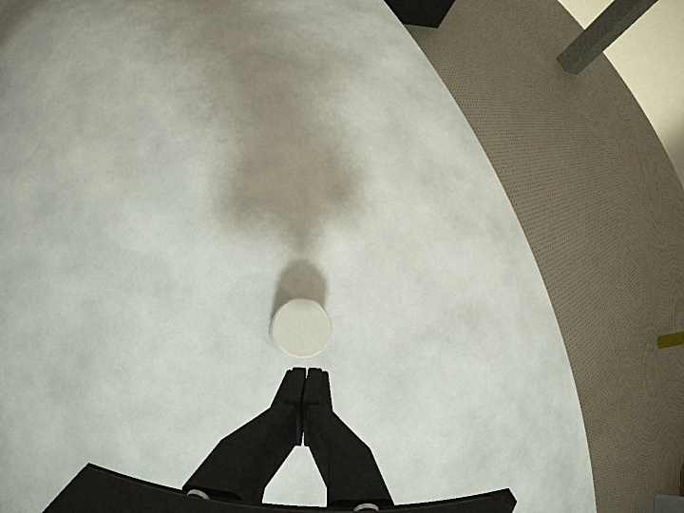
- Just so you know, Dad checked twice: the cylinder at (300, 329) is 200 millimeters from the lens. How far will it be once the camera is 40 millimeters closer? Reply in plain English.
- Going by the figure you gave, it's 160 millimeters.
